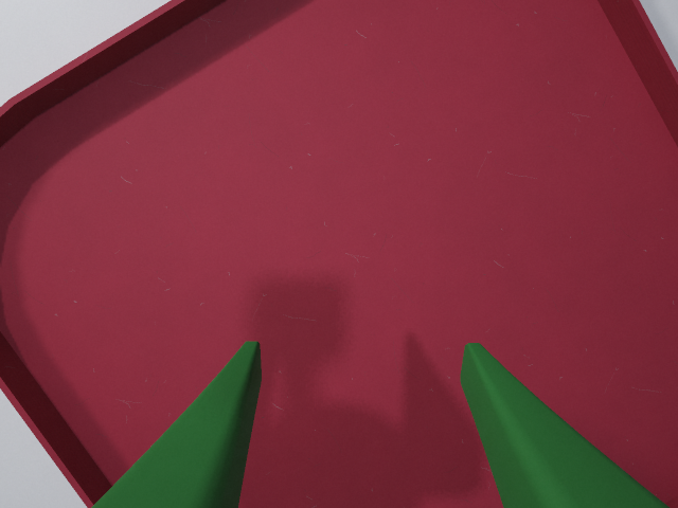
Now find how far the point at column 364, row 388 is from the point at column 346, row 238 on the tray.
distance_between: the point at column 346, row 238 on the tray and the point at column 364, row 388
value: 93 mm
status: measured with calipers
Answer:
93 mm
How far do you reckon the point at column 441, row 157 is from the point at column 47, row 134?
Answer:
228 mm
